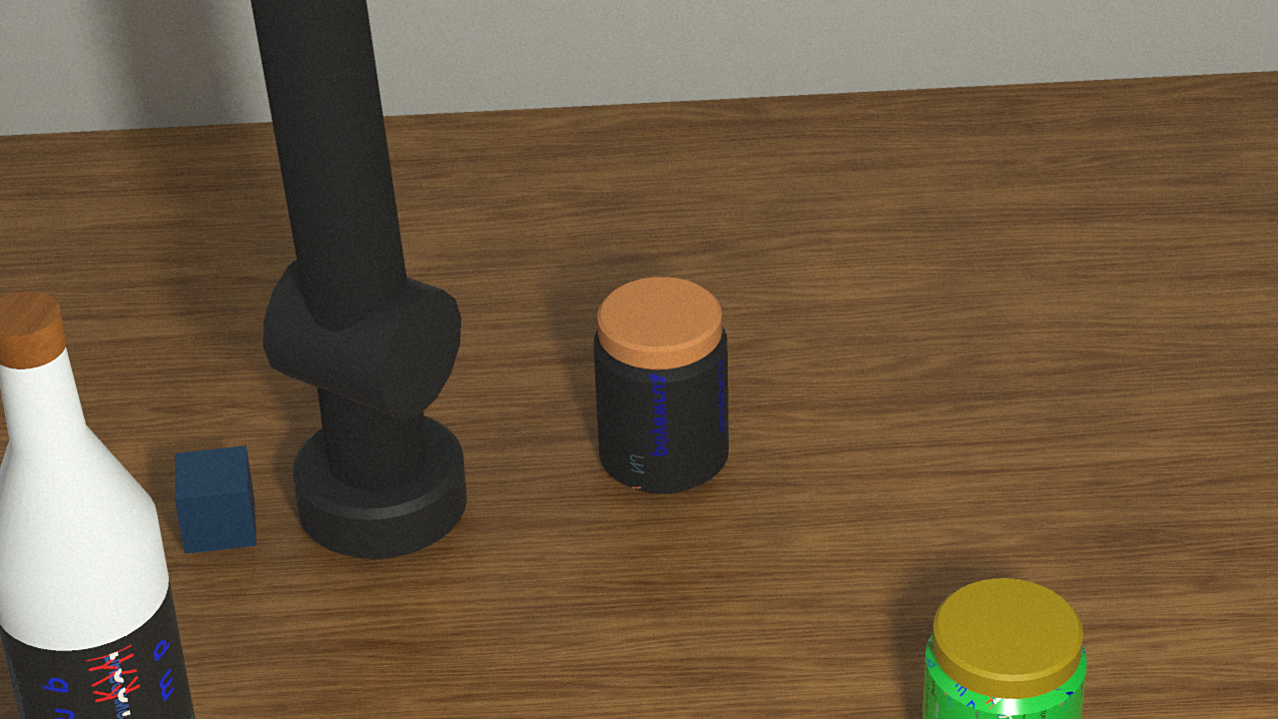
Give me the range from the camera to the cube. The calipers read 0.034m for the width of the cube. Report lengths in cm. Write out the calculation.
Physical span = 3.4 cm (from the question)
Endpoints: (176, 504), (252, 495)
Span in the image = sqrt((252 - 176)^2 + (504 - 495)^2) = 77 px
Focal length ≈ 2690 px
Distance from the camera = focal length * physical span / span in the image = 2690 * 3.4 / 77 = 118.8 cm
